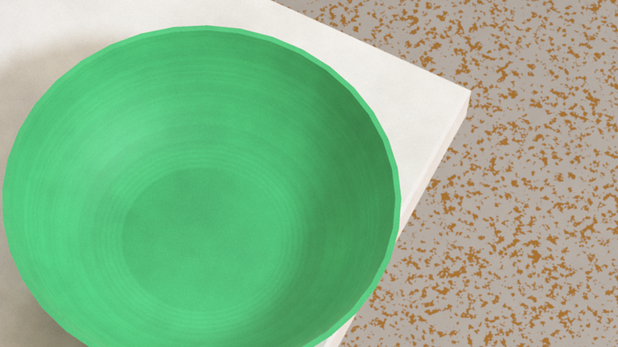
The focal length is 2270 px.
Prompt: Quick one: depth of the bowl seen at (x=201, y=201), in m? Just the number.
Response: 1.156

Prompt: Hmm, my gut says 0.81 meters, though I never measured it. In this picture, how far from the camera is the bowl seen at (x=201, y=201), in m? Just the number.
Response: 1.156

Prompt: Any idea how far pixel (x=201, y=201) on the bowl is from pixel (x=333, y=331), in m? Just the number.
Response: 0.122

